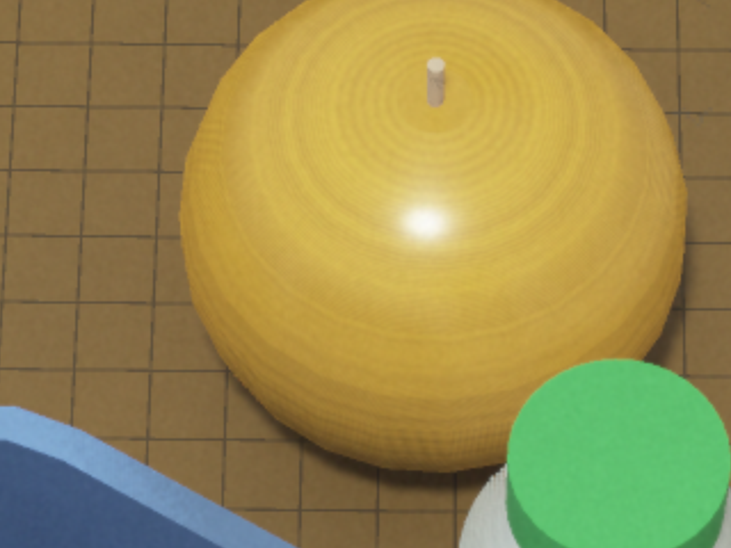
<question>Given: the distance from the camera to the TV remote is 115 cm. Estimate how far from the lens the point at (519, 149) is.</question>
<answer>70 cm</answer>
